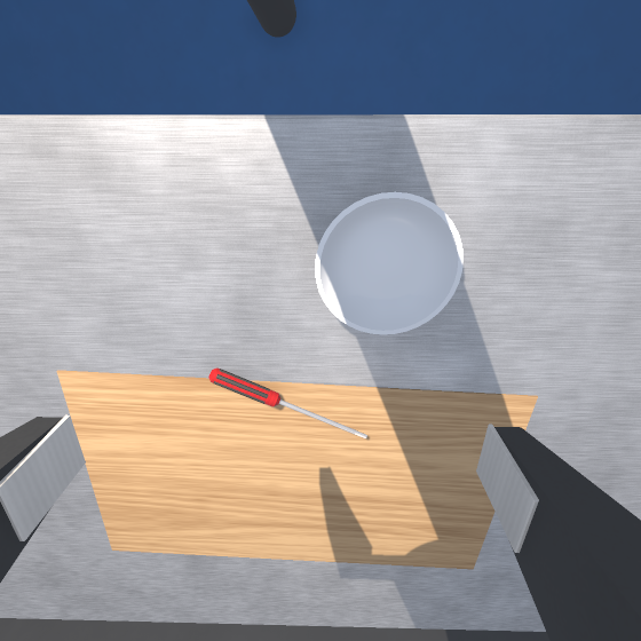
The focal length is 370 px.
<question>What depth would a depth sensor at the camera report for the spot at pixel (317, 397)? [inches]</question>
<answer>Roughly 10.9 in.</answer>
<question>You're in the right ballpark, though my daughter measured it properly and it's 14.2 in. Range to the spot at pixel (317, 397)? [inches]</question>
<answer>That's given as 14.2 in.</answer>
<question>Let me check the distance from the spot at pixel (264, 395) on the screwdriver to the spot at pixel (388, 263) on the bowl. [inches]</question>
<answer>I get 6.5 in.</answer>
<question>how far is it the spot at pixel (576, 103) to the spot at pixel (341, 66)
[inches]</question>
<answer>30.7 in</answer>
